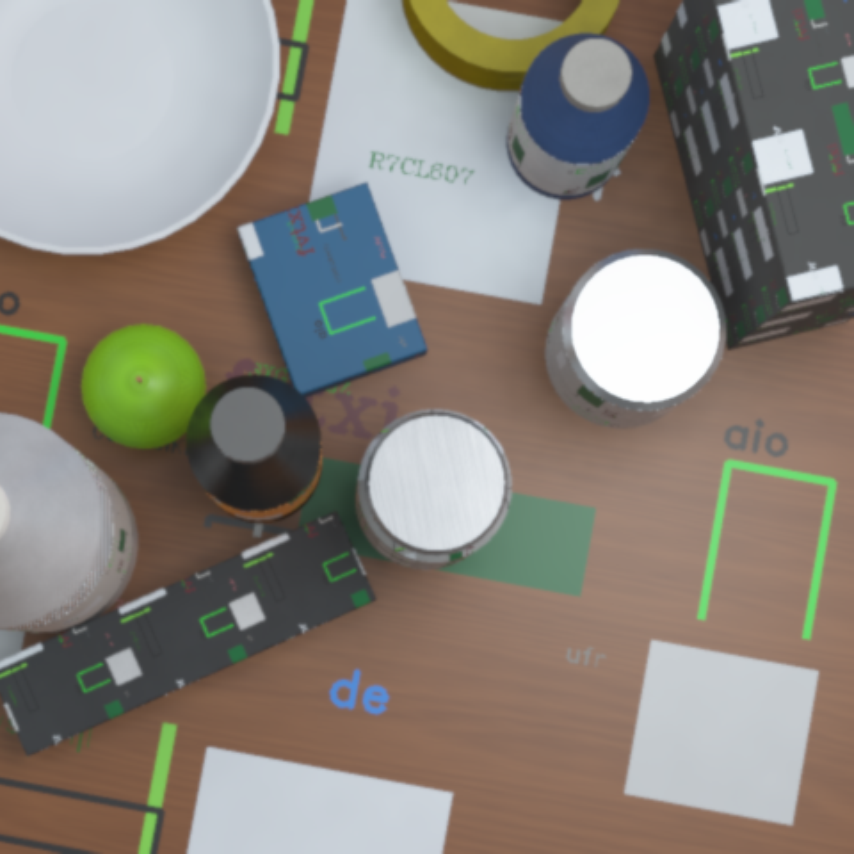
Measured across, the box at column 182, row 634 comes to 4.7 cm.
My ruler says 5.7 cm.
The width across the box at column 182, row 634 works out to 5.7 cm.
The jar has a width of 8.6 cm.
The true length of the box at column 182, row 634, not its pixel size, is 22.2 cm.
